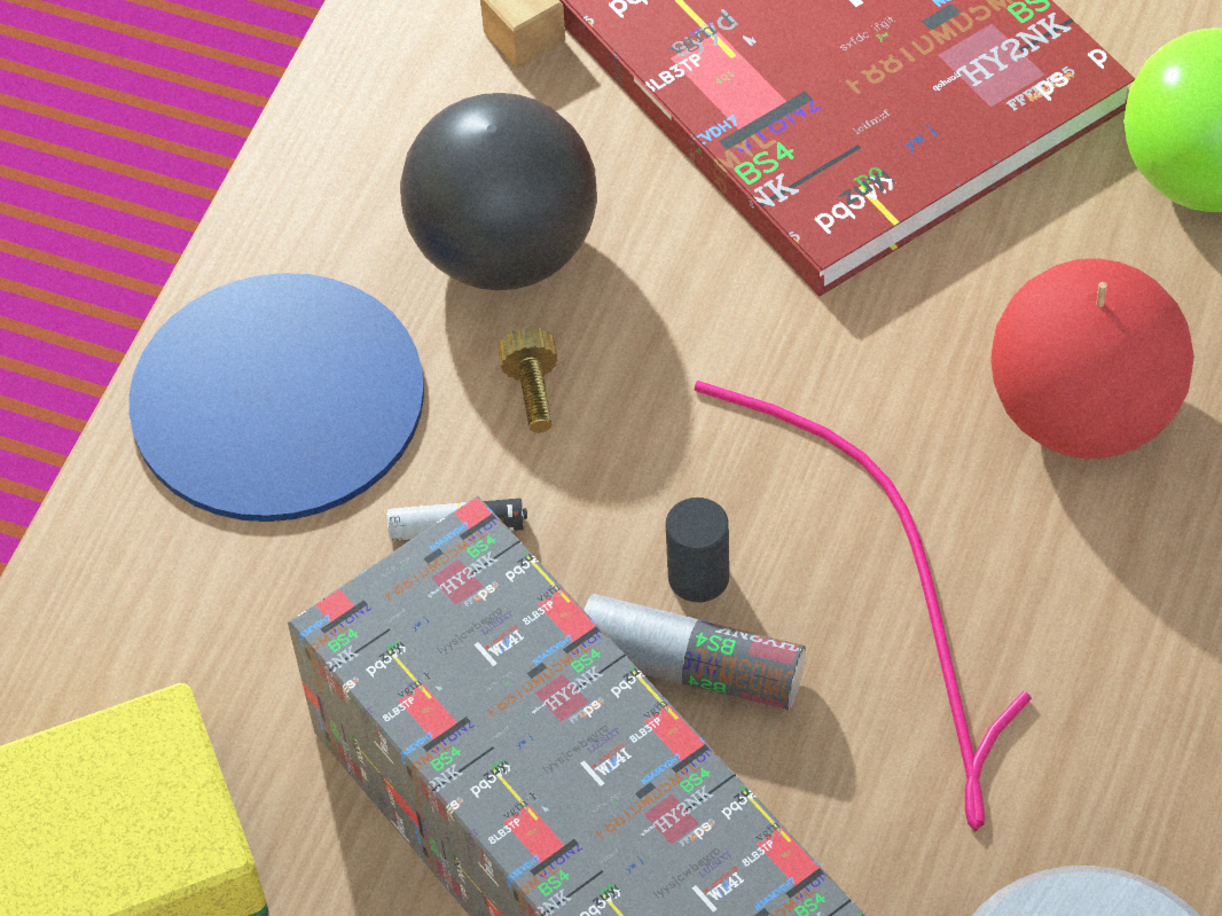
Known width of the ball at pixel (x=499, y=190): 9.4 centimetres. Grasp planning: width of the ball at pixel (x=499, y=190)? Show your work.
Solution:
Real size: about 9.4 cm (your figure)
Answer: 9.4 cm
